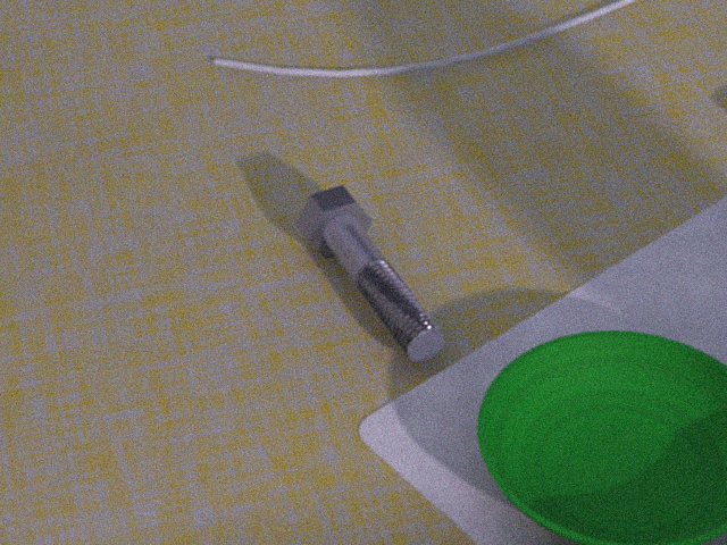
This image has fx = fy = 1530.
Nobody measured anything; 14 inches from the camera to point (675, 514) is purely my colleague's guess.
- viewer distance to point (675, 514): 25.6 inches.
